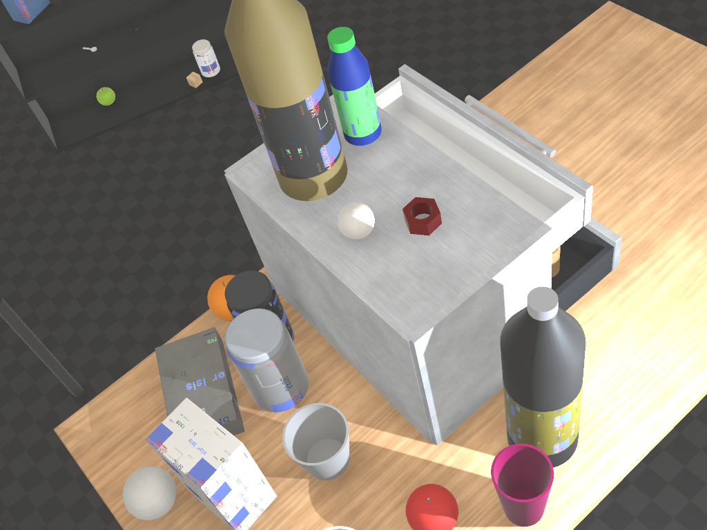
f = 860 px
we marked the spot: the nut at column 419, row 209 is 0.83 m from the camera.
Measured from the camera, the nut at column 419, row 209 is 0.83 m away.
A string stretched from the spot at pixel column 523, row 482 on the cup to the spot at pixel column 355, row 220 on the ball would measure 0.31 m.
